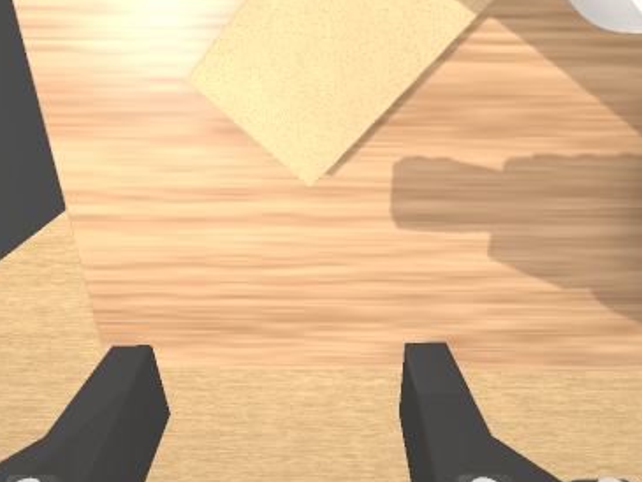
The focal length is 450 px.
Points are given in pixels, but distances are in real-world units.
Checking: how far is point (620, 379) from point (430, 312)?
It comes to 1577 millimetres.
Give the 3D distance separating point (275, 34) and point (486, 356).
Around 259 millimetres.
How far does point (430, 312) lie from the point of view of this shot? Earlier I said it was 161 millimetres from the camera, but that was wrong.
Somewhere near 309 millimetres.
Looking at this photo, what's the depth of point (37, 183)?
That's 559 millimetres.
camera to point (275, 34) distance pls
201 millimetres or so.
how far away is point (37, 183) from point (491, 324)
Roughly 550 millimetres.
